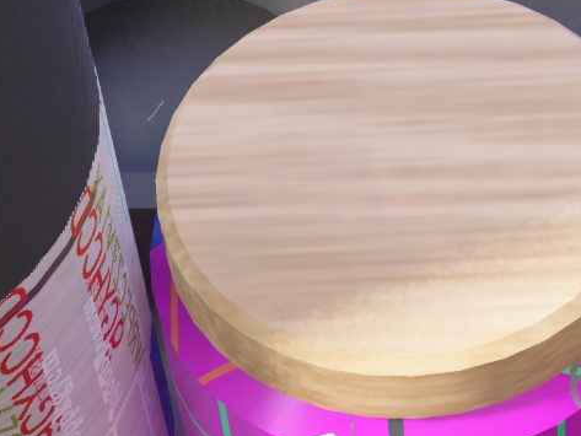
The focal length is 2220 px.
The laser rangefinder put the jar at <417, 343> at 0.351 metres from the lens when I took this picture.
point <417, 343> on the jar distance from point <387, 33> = 0.067 metres.
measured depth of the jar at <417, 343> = 0.351 metres.
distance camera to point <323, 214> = 0.368 metres.
